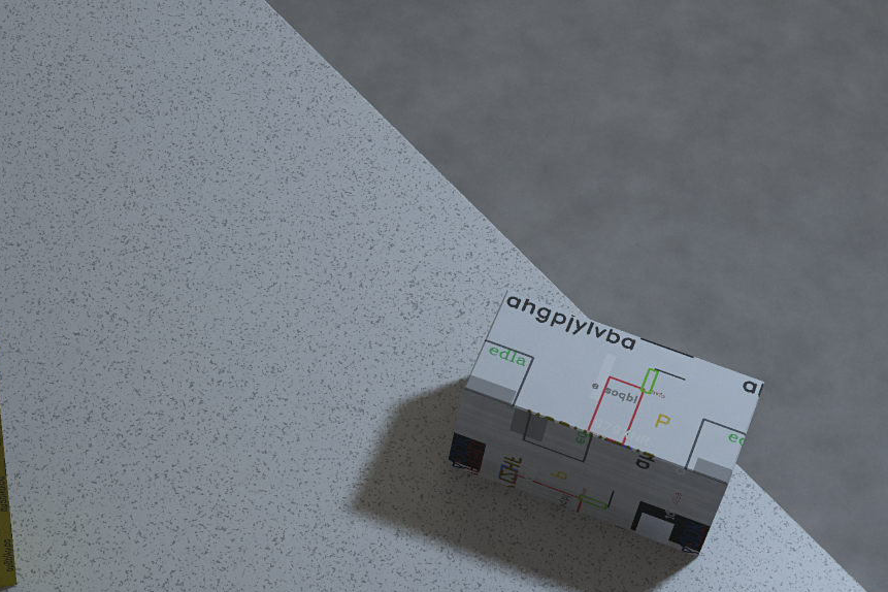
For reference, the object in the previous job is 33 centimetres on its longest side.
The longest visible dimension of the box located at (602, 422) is 12.6 centimetres.
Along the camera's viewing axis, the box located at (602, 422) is 104.6 centimetres out.
